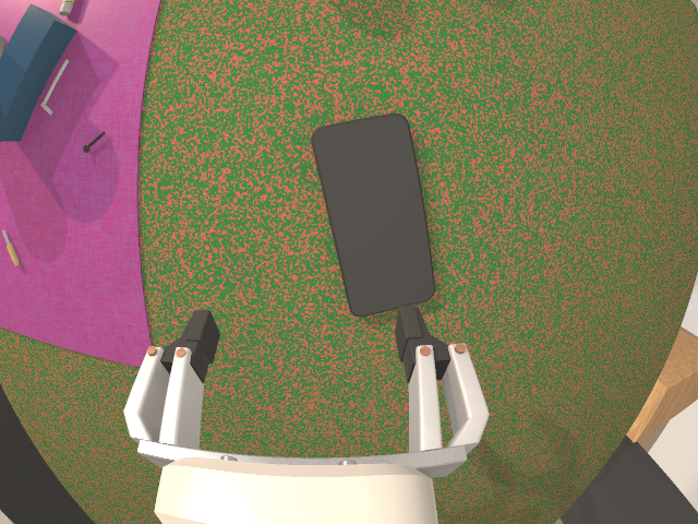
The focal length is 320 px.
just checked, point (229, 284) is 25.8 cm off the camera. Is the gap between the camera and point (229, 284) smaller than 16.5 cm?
no
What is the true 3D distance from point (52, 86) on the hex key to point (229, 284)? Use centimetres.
Measured in 3D, the distance from point (52, 86) on the hex key to point (229, 284) is 27.6 cm.
